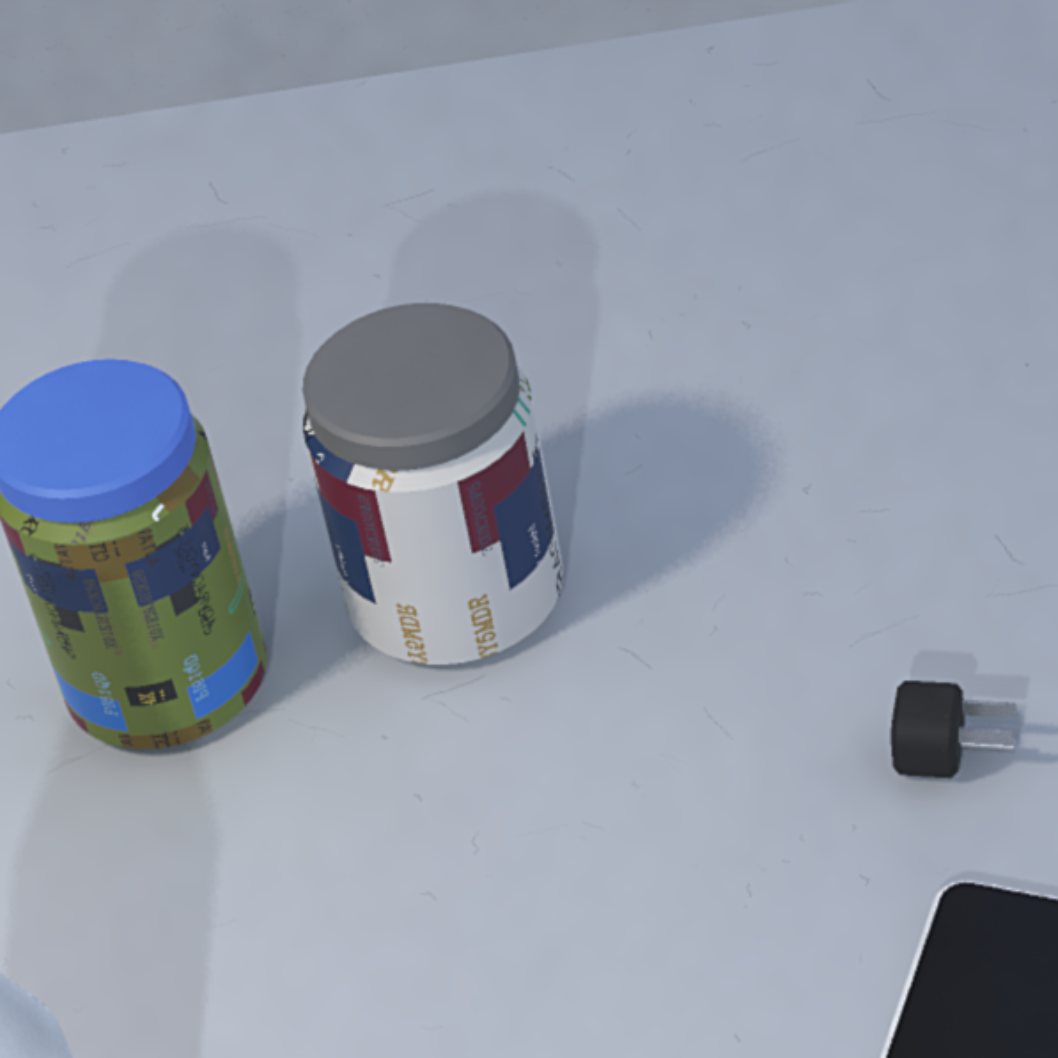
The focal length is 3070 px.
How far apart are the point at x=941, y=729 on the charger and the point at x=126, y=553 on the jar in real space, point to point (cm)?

28 centimeters

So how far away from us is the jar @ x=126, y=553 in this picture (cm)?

102.7 centimeters

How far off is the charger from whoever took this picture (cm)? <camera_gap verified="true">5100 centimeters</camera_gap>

I think there's been a mix-up: it looks like 103.4 centimeters, not 5100 centimeters.

